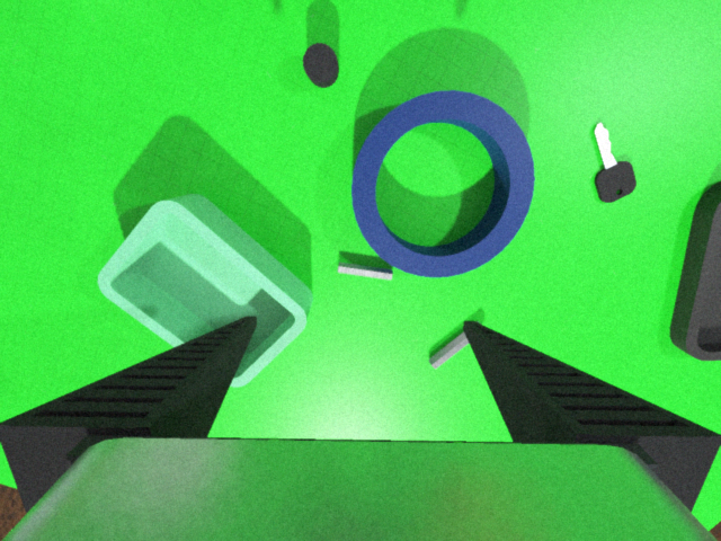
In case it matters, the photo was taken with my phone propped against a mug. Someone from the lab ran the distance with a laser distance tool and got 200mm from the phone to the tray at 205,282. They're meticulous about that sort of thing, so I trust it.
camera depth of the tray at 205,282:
200mm
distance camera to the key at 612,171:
182mm
